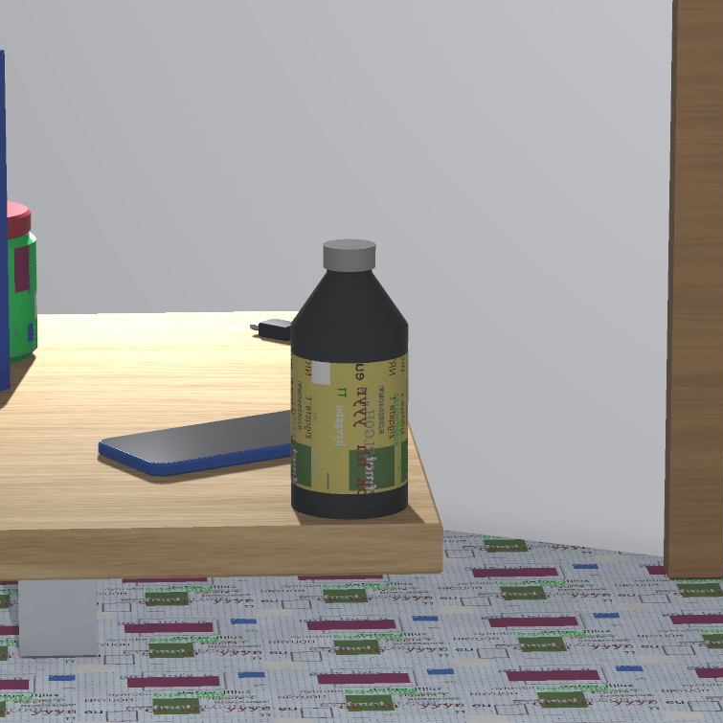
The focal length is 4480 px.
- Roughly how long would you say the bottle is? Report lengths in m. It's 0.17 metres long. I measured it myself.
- 0.17 metres
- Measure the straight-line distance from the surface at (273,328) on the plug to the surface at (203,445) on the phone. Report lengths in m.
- about 0.35 metres
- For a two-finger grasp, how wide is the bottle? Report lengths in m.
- about 0.07 metres
